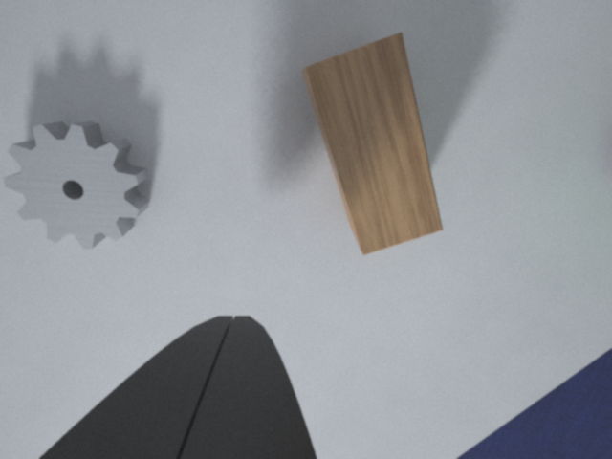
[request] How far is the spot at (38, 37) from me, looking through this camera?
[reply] The distance from the camera to the spot at (38, 37) is 12 cm.
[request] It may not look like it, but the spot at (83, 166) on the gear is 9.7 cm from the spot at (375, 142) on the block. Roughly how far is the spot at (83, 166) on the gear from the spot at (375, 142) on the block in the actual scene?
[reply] From the spot at (83, 166) on the gear to the spot at (375, 142) on the block it is 9.7 cm.
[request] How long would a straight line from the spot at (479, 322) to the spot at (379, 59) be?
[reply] A straight line from the spot at (479, 322) to the spot at (379, 59) would be 12.9 cm long.
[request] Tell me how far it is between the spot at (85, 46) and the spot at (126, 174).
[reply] From the spot at (85, 46) to the spot at (126, 174) it is 4.3 cm.
